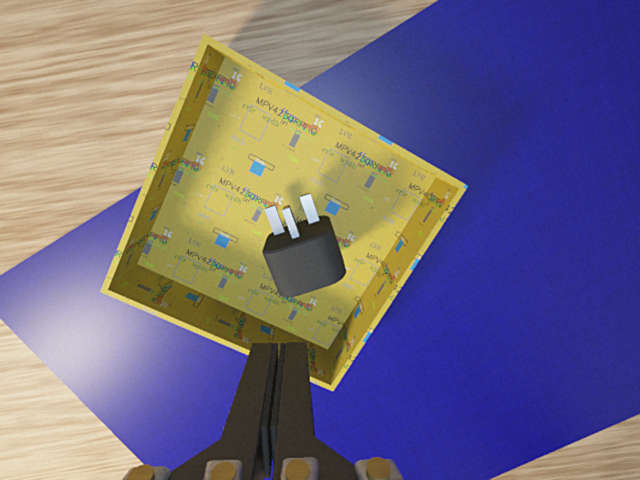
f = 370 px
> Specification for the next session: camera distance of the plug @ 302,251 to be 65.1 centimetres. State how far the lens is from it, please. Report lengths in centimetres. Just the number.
19.7
